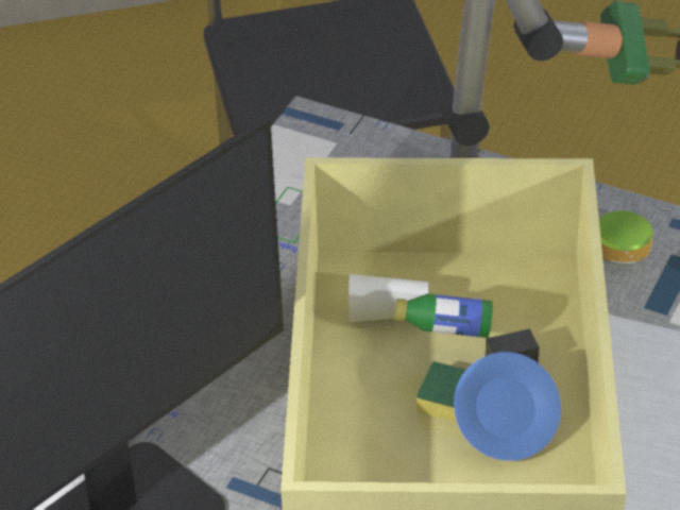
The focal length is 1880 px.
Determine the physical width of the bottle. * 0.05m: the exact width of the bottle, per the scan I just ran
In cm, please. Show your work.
Physical span: about 5.0 cm, as given
Answer: 5.0 cm
